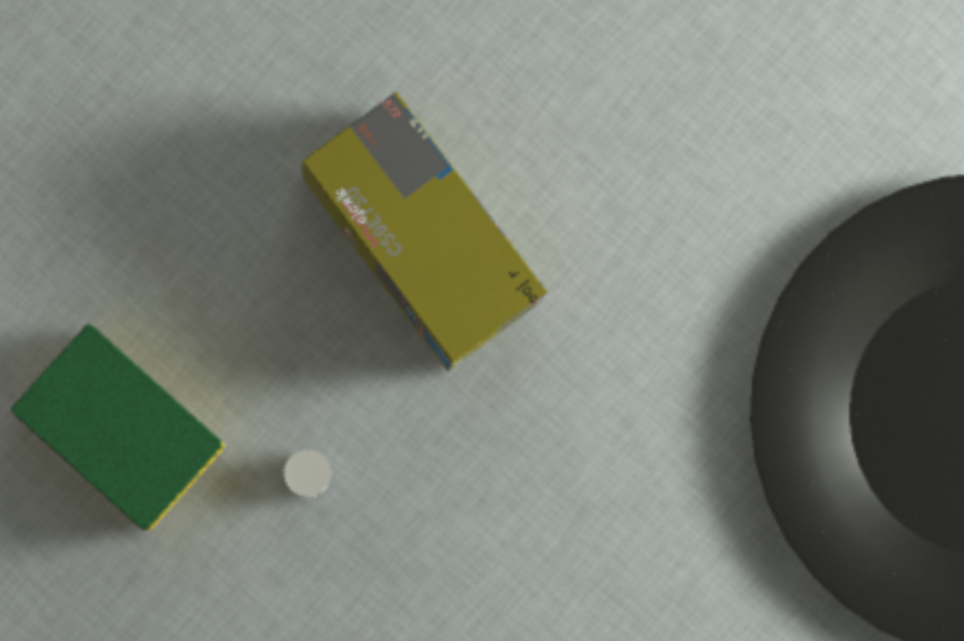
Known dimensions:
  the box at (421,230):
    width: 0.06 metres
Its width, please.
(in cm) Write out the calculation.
Physical size = 6.0 cm (as stated)
There's nothing to calculate: the width is 6.0 cm.
